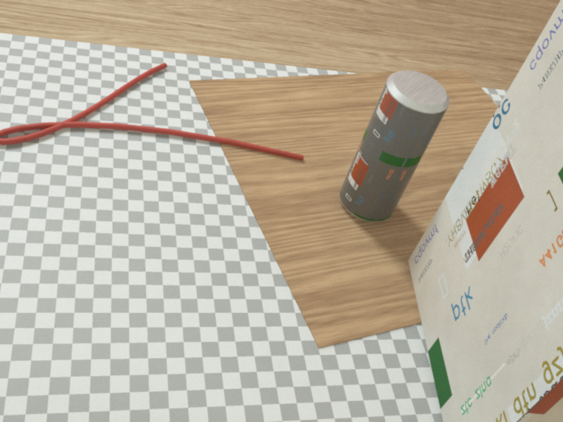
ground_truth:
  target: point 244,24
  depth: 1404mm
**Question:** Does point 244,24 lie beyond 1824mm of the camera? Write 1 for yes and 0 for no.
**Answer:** 0

